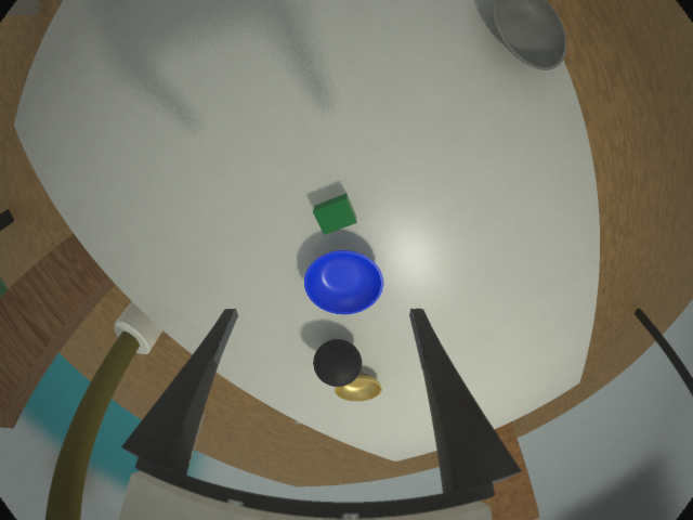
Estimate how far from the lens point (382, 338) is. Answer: Approximately 359 mm.
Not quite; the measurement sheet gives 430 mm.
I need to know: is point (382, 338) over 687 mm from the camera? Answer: No.
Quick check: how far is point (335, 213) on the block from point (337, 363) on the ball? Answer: Straight line: 219 mm.
